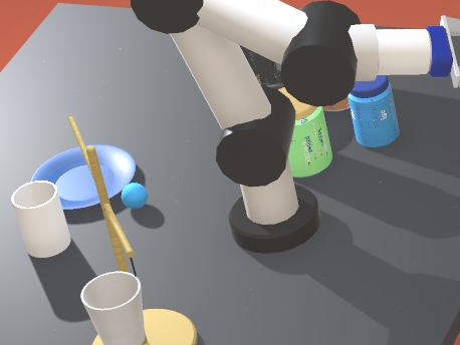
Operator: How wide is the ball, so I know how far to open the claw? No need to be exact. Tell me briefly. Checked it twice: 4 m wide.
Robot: That 4 m doesn't fit this picture. I'd estimate 4 cm.
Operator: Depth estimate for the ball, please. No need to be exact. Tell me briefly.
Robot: Maybe 366 cm.
